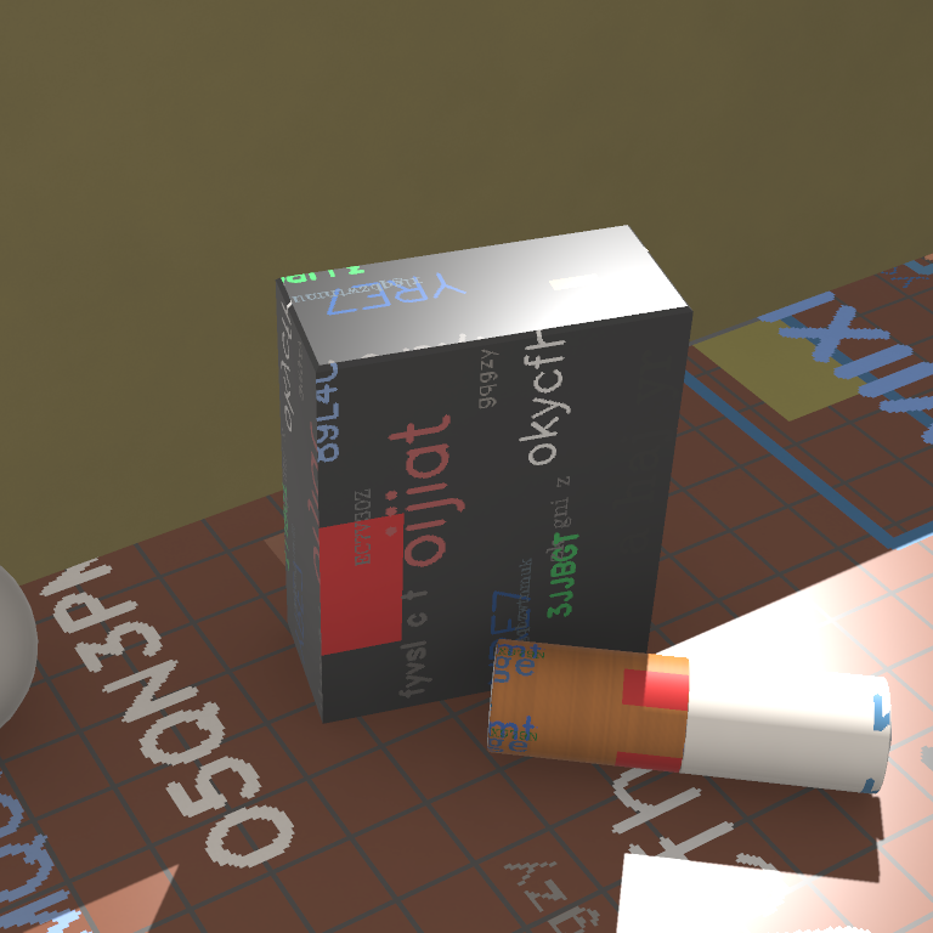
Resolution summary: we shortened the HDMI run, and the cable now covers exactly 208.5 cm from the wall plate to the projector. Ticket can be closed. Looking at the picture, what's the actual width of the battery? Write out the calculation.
Distance from the camera: about 32.8 cm
Endpoints: (685, 773), (696, 658)
Size in the image = sqrt((696 - 685)^2 + (773 - 658)^2) = 116 px
Focal length: about 1820 px
Physical size = distance from the camera * size in the image / focal length = 32.8 * 116 / 1820 = 2.1 cm
